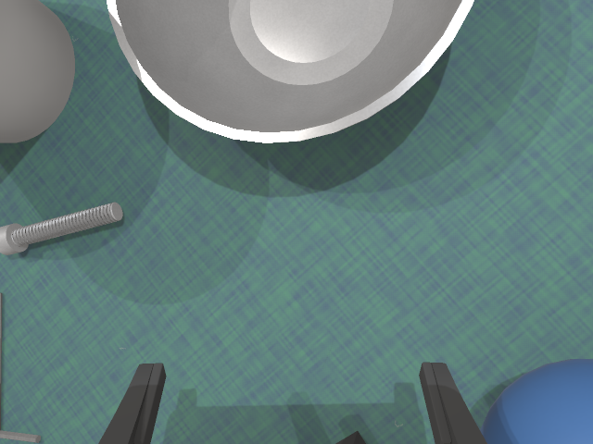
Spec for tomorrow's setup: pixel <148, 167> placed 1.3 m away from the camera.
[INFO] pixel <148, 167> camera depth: 0.205 m
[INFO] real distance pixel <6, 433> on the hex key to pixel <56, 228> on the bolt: 0.095 m
